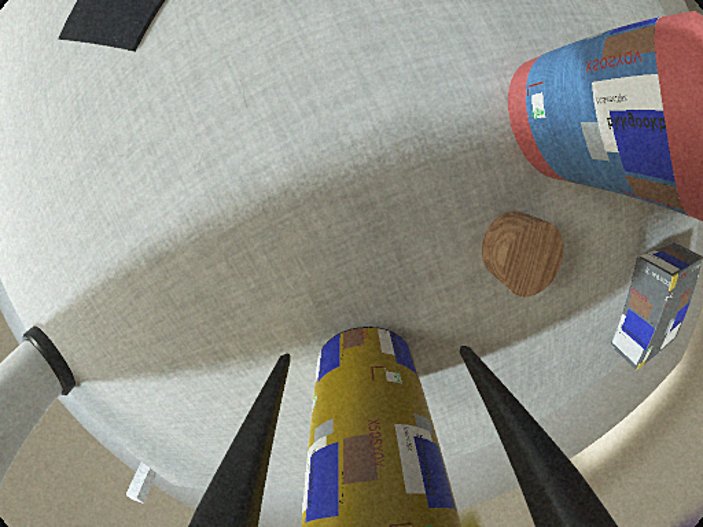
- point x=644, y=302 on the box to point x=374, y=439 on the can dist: 23.4 centimeters
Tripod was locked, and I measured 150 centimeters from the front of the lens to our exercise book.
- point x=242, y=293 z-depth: 13 centimeters
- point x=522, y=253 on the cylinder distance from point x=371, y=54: 10.8 centimeters
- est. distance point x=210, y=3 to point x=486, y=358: 25.7 centimeters
